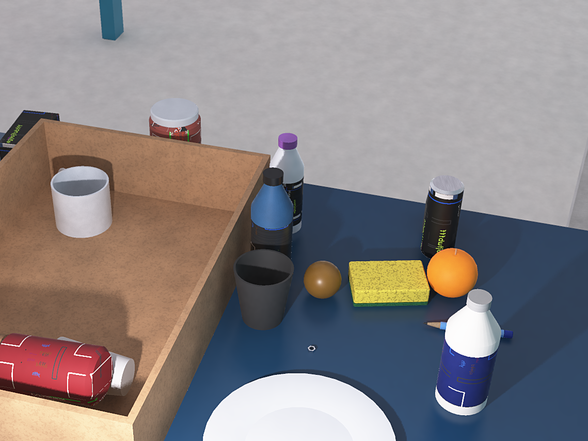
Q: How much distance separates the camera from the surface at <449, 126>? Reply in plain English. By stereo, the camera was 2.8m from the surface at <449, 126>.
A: In camera coordinates, the surface at <449, 126> has a depth of 2.8m.
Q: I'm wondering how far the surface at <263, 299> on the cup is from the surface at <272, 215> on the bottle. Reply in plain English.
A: The Euclidean distance from the surface at <272, 215> on the bottle to the surface at <263, 299> on the cup measures 0.11m.
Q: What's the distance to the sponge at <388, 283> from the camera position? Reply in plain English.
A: Seen from the camera, the sponge at <388, 283> lies at a depth of 1.27m.
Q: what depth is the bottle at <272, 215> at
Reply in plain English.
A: In camera coordinates, the bottle at <272, 215> has a depth of 1.23m.
